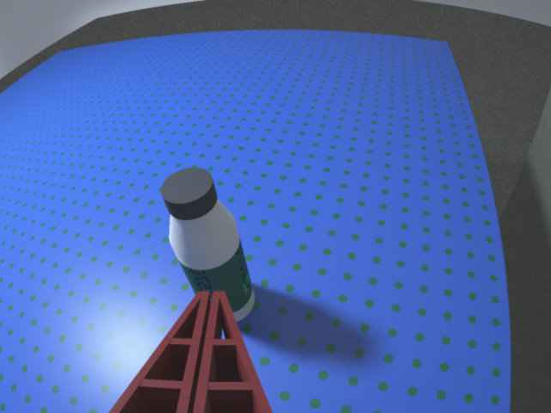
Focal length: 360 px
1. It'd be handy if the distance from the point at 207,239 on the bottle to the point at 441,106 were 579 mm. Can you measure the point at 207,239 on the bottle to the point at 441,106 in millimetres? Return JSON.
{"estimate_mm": 417}
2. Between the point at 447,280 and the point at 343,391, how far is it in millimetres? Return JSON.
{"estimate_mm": 128}
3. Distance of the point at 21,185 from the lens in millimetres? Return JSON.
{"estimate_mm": 430}
